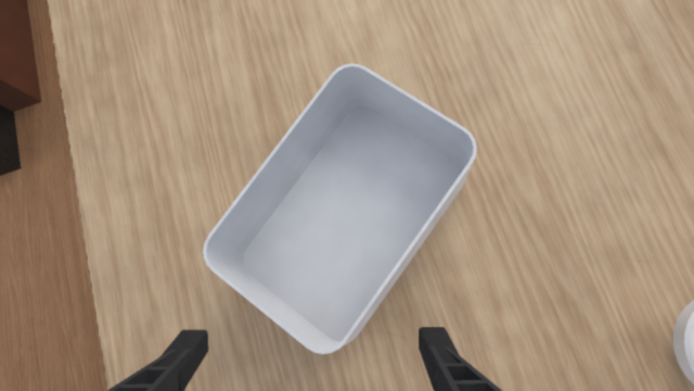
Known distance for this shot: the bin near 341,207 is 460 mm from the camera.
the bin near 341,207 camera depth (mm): 460
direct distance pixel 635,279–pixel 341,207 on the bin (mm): 269
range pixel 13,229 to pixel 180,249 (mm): 1251
